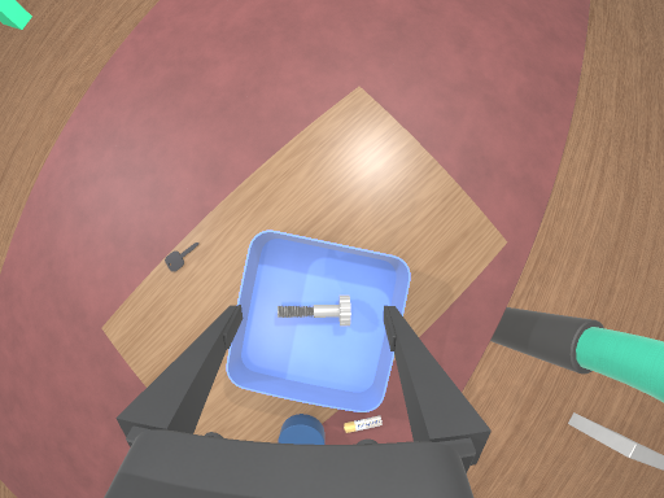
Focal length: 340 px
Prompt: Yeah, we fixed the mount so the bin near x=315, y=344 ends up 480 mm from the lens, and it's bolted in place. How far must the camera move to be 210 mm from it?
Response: 270 mm

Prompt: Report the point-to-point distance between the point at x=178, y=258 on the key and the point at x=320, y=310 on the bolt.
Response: 233 mm

